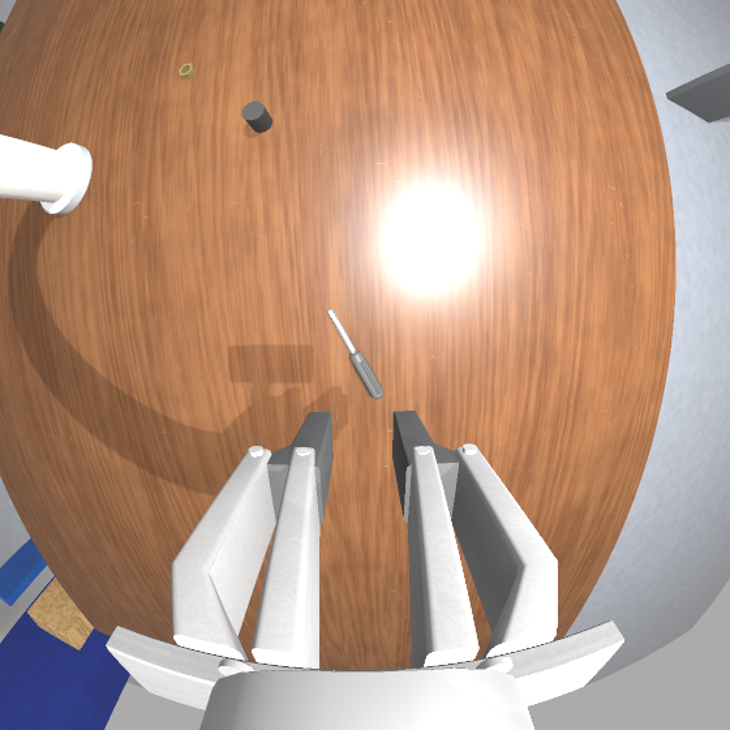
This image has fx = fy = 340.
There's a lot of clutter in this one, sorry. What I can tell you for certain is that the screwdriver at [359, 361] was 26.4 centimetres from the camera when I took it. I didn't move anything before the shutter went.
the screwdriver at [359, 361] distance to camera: 26.4 centimetres
